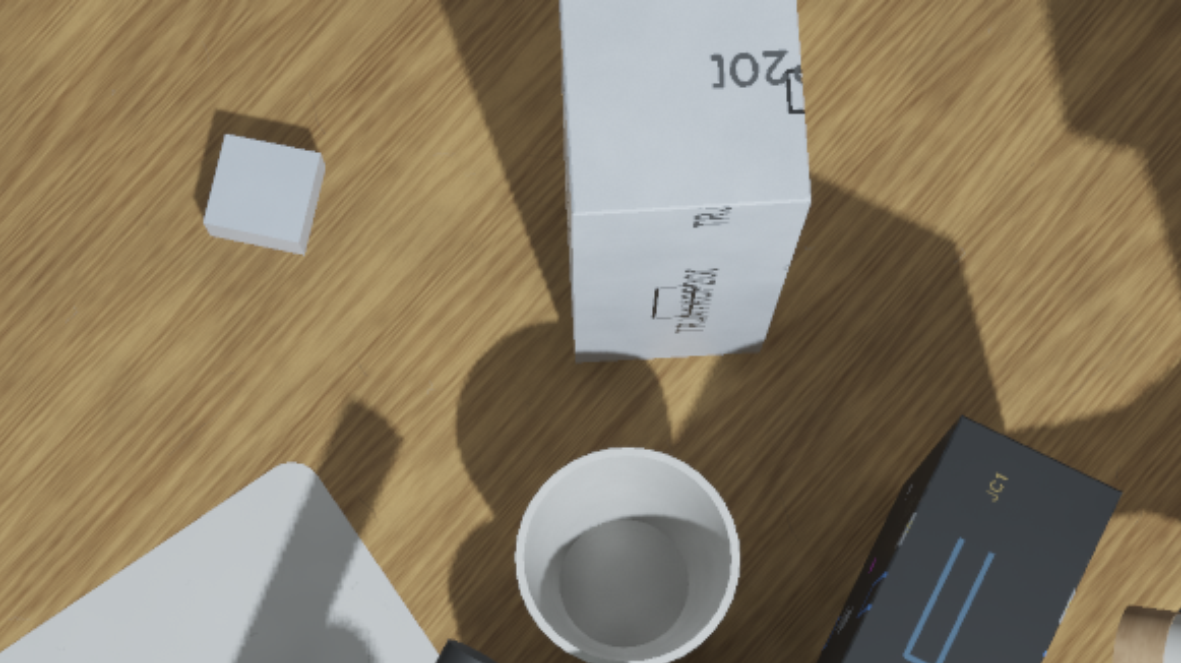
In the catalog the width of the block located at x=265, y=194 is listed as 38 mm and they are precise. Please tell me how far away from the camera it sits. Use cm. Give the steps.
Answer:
Physical size = 3.8 cm (from the question)
Edges: (214, 182), (315, 205)
Apparent size = √((315 - 214)² + (205 - 182)²) = 104 px
Focal length ≈ 2360 px
Depth = focal length × physical size / apparent size = 2360 × 3.8 / 104 = 86.2 cm
